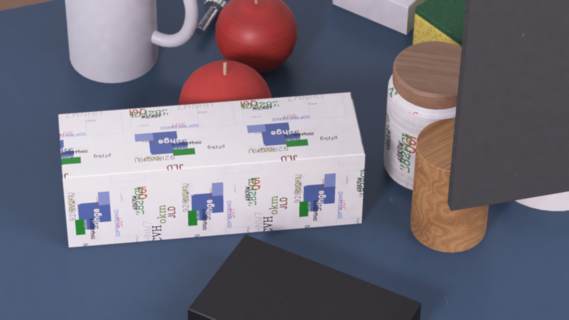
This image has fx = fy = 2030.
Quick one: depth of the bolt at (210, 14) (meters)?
1.6 m.
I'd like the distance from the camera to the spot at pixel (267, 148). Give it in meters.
1.4 m.
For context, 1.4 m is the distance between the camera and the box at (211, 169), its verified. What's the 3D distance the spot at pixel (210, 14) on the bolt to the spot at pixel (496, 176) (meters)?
0.4 m.
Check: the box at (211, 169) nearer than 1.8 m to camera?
Yes.
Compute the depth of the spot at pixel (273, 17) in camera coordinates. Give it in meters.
1.5 m.
